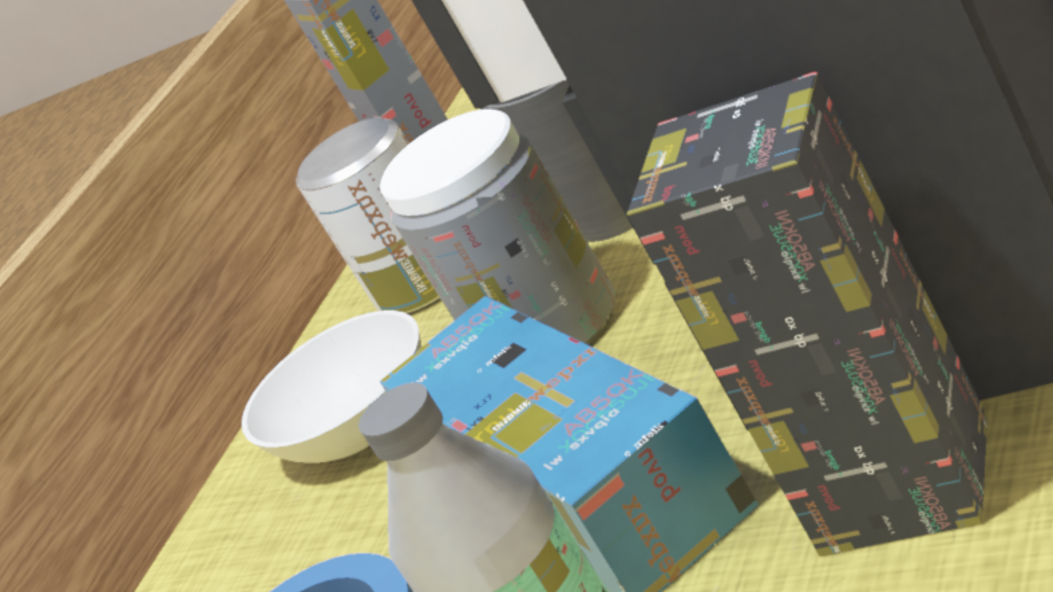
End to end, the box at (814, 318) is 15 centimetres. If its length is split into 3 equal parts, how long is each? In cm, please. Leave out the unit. 5
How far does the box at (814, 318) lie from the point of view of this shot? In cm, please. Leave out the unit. 55.2
